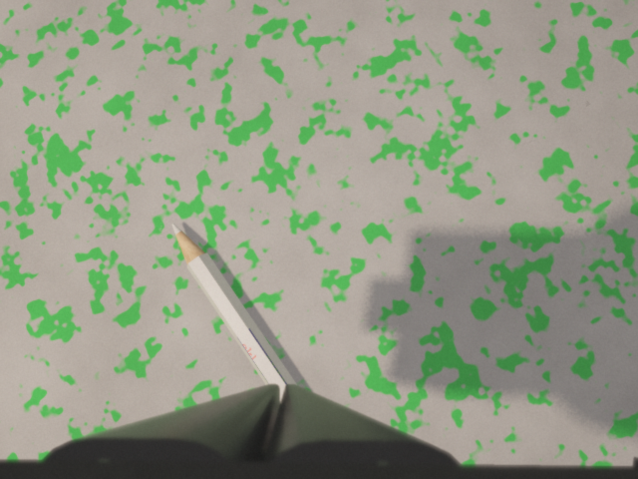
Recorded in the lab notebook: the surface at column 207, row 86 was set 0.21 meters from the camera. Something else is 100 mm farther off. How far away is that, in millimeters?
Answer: 310 mm
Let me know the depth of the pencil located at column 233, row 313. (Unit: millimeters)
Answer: 191 mm
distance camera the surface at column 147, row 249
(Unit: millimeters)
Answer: 206 mm
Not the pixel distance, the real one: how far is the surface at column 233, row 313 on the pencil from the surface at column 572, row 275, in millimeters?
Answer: 143 mm
